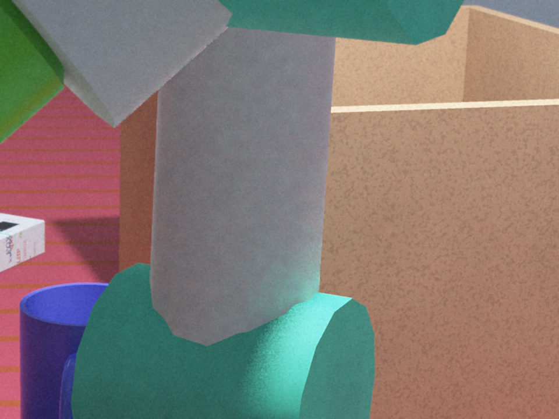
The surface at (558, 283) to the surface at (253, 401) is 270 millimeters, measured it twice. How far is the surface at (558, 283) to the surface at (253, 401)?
270 millimeters.

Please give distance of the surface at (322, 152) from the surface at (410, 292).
175 millimeters.

